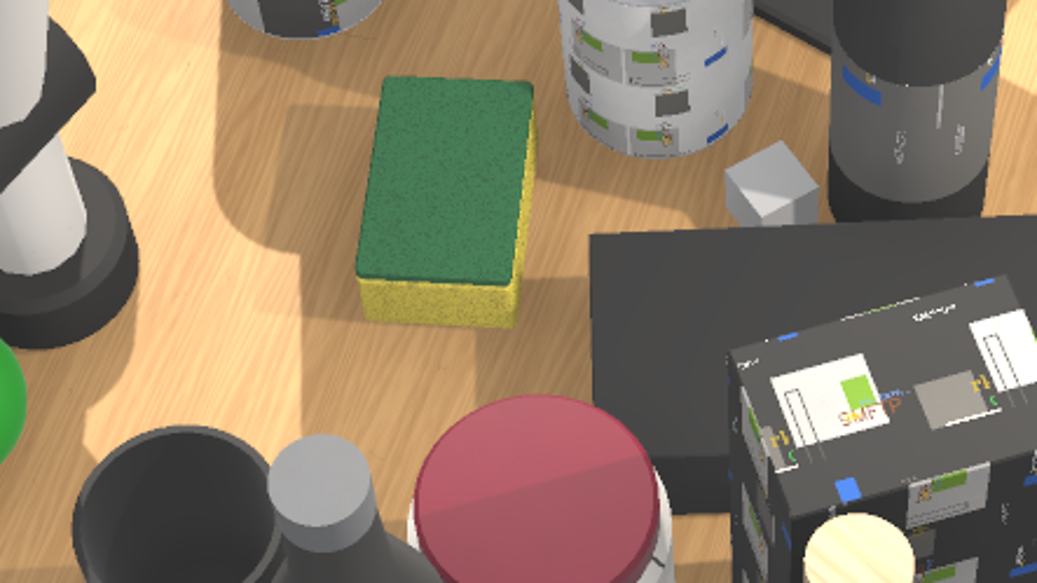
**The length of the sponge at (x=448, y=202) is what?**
About 9.7 cm.

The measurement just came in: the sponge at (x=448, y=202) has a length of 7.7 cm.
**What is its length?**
7.7 cm.

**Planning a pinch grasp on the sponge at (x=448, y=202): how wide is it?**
About 5 cm.

